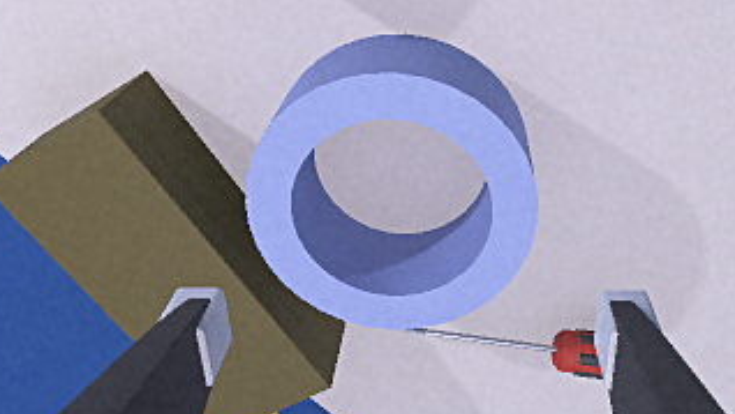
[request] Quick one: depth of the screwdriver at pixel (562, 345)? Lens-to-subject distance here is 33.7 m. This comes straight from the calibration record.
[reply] About 33.7 cm, going by the photo. Is 33.7 m a typo?
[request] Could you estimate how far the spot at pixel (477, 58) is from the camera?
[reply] 29.2 cm
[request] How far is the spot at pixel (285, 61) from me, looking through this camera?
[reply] 30.3 cm
